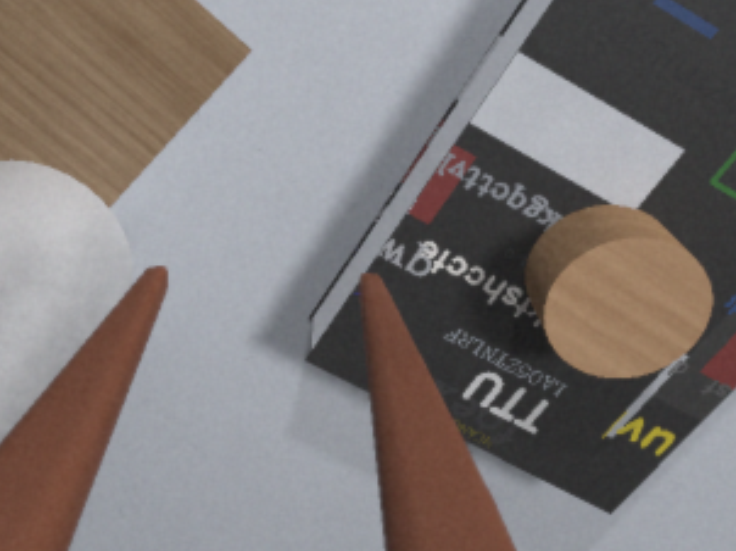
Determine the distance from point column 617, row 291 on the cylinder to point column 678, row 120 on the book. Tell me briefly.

Just about 58 millimetres.

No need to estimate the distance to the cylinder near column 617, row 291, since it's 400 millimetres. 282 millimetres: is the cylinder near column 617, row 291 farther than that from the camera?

Yes.

